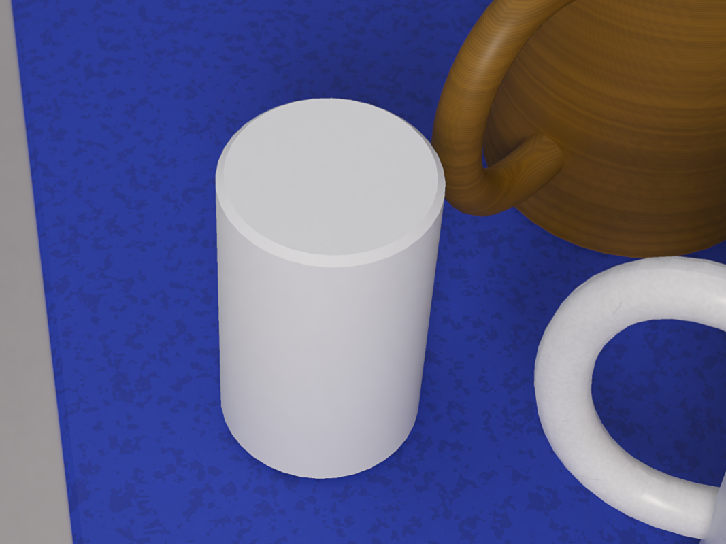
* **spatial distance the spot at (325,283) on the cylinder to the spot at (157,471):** 7 centimetres.
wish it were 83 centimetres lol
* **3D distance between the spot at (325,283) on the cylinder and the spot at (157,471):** 7 centimetres.
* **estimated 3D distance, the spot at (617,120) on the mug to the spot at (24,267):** 91 centimetres.
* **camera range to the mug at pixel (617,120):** 36 centimetres.
